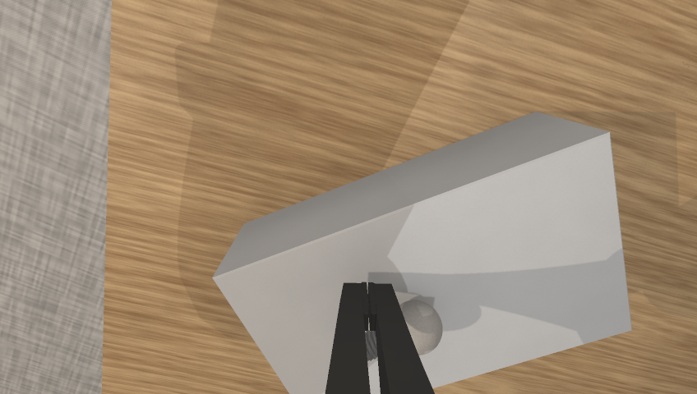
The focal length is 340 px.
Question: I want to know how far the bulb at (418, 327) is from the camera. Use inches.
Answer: Its depth is about 5.2 in.

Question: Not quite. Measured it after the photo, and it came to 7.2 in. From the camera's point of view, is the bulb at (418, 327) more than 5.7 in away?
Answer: Yes

